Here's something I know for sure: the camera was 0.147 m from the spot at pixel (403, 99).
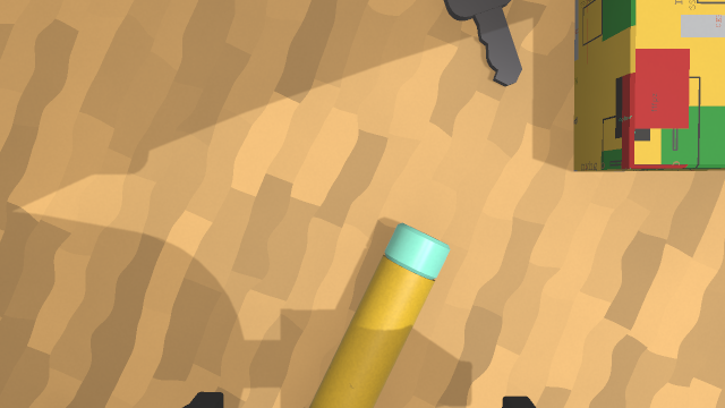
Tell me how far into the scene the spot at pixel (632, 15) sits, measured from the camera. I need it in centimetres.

11.9 cm.

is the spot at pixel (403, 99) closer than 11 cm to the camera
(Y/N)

N

